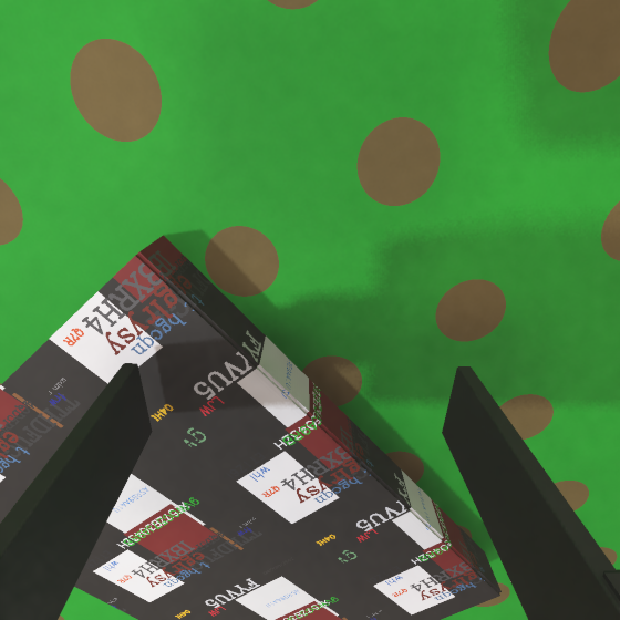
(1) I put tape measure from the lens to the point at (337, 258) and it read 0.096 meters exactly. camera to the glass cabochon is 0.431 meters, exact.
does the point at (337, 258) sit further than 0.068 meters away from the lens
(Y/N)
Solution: Y
